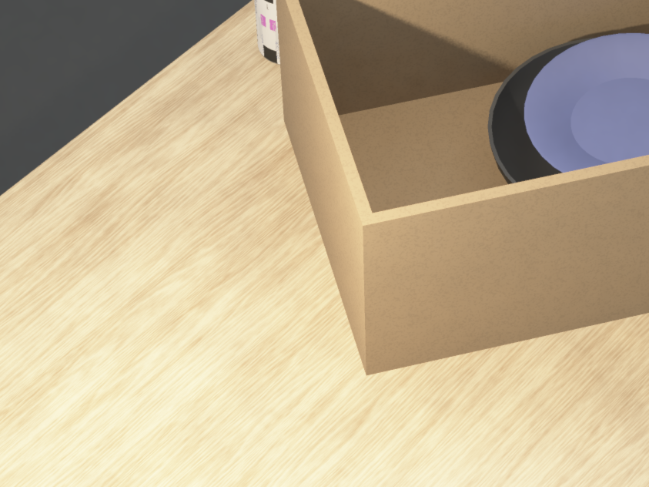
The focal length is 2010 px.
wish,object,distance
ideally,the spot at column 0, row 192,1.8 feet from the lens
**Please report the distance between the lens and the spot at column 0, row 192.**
Maybe 8.3 feet.

